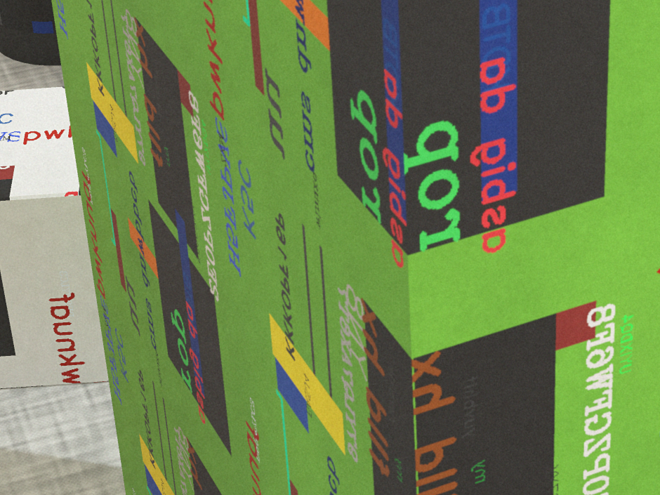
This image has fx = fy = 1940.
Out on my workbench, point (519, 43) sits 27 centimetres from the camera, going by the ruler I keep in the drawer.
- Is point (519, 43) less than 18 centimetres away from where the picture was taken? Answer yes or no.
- No.
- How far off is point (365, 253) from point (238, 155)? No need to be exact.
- 6 centimetres.
